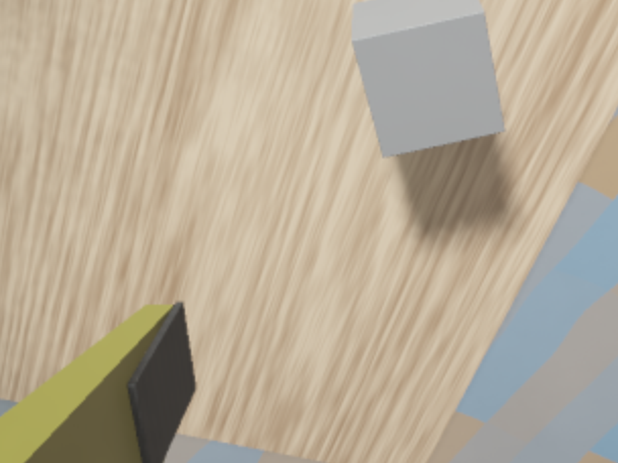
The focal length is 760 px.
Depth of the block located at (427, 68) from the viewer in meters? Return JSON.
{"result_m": 0.276}

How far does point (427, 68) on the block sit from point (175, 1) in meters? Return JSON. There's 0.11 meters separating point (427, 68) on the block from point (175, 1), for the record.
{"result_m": 0.11}

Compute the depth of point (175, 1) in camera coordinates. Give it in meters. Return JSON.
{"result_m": 0.315}

